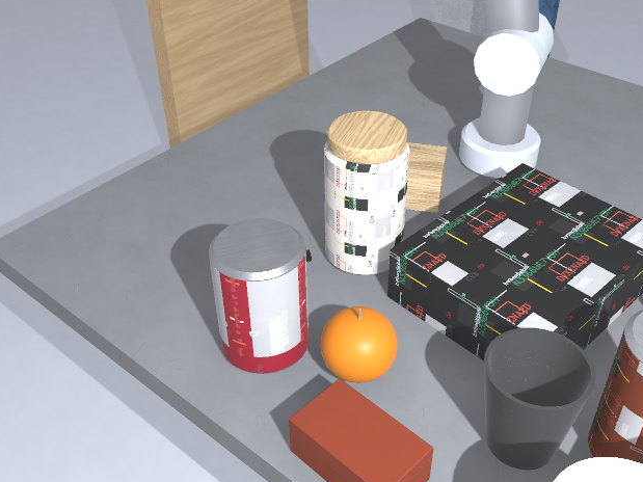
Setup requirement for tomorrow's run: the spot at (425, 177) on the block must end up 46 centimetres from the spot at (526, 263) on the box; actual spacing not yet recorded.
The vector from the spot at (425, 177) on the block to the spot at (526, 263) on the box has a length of 16.8 centimetres.
